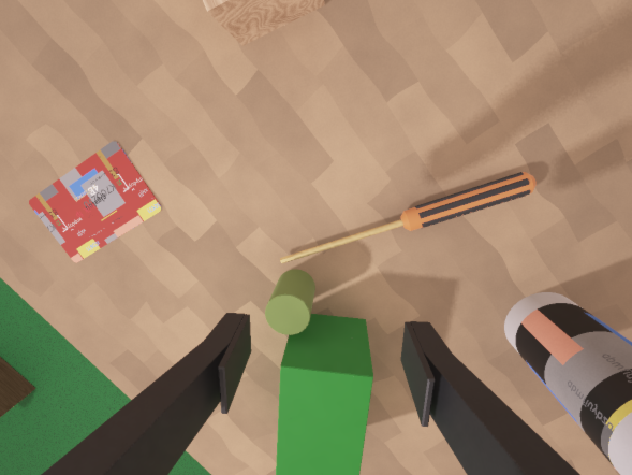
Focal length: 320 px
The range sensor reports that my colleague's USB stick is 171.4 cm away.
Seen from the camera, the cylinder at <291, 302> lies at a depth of 18.9 cm.
